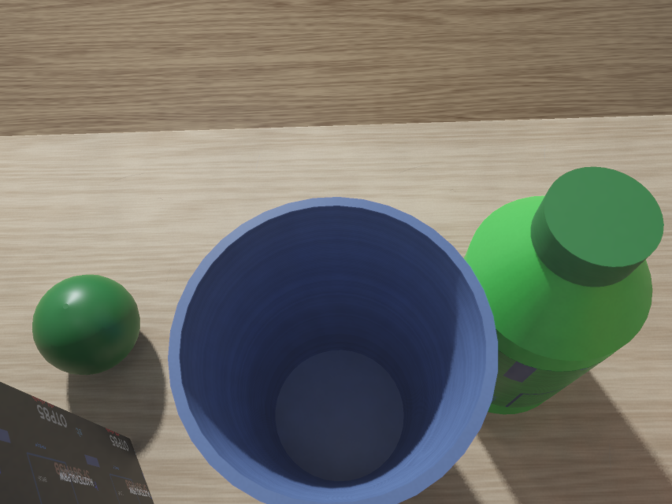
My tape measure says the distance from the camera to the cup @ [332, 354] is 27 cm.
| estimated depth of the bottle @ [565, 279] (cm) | 17 |
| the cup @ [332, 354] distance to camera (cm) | 27 |
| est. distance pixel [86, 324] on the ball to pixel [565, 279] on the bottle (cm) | 19 |
